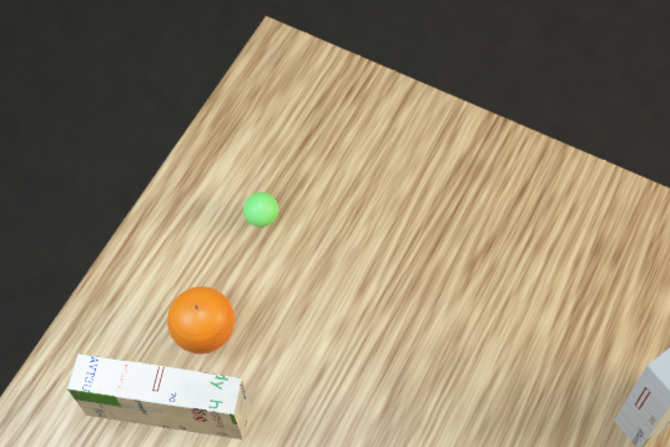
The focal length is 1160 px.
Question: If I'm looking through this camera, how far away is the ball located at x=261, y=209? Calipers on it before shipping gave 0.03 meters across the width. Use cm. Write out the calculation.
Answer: Real size = 3.0 cm, as given
Edge pixels: (243, 209), (277, 209)
Size in pixels = 277 - 243 = 34 px
Distance from the camera = focal length · real size / size in pixels = 1160 · 3.0 / 34 = 102.4 cm
